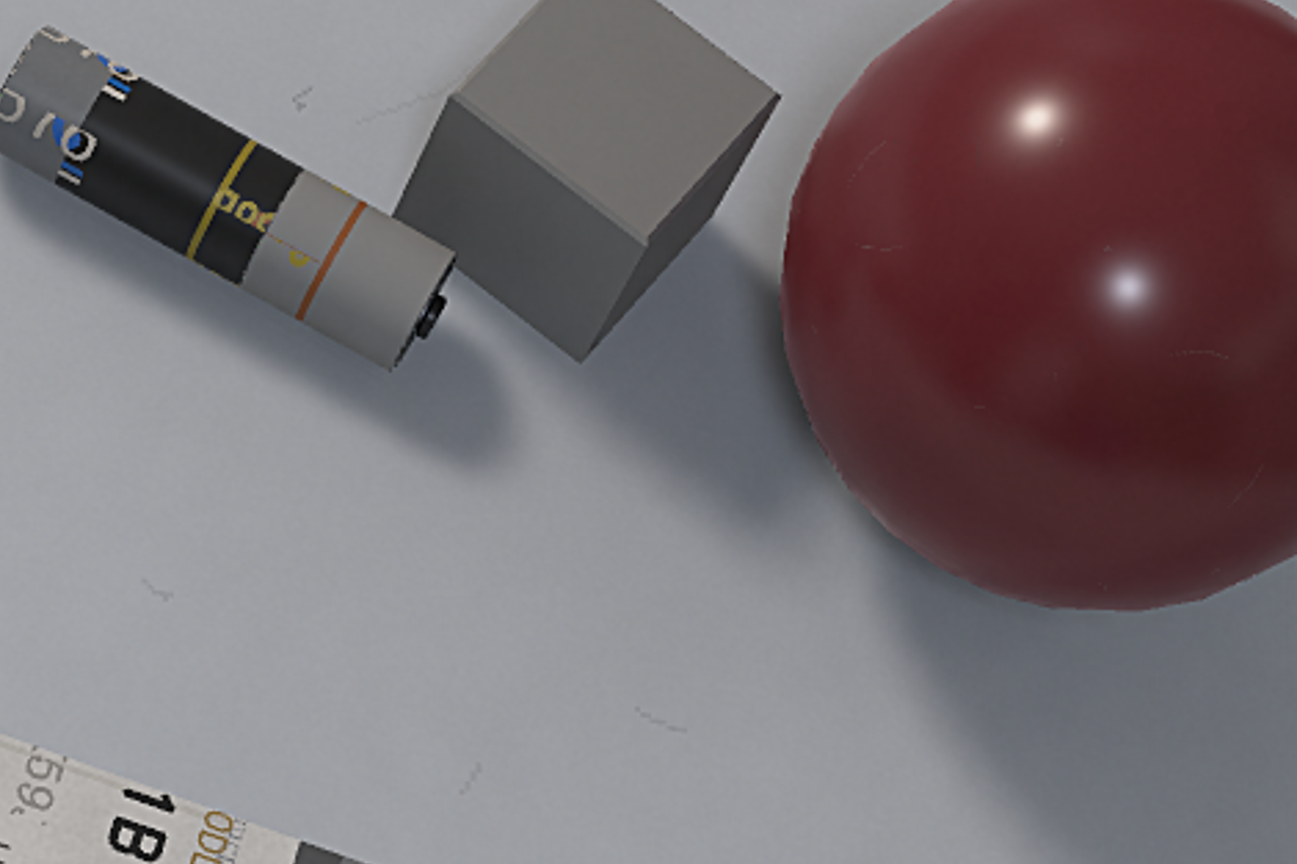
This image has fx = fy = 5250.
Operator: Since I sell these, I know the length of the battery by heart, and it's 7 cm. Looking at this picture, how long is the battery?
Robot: 7 cm
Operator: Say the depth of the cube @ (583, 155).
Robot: Approximately 74.6 cm
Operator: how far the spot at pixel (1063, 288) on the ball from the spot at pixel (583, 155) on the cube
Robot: Approximately 8 cm
